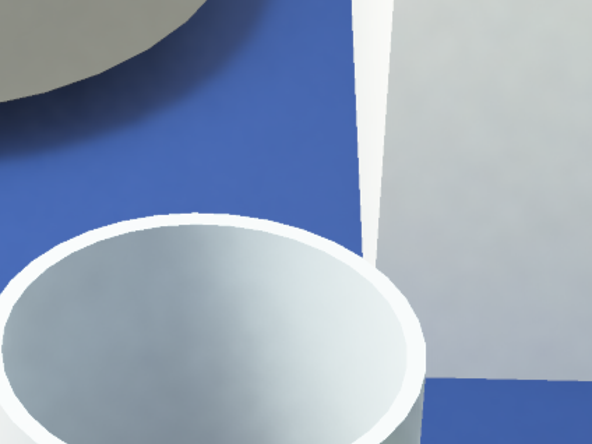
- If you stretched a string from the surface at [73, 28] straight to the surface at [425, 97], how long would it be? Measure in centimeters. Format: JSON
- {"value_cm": 13.4}
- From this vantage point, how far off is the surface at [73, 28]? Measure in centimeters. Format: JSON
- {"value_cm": 81}
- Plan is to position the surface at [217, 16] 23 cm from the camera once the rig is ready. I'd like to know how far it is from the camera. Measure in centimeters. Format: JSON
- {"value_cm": 83.4}
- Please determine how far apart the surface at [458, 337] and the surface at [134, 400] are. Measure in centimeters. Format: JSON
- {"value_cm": 10.1}
